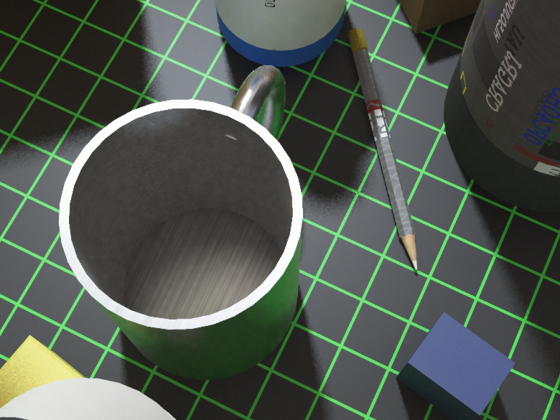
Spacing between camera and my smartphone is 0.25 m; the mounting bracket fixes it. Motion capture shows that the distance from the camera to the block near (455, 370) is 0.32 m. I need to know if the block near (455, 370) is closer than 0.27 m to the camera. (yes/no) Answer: no
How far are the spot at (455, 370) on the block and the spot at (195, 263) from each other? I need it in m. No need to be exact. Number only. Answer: 0.11
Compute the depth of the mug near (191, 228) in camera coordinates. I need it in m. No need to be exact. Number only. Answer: 0.37
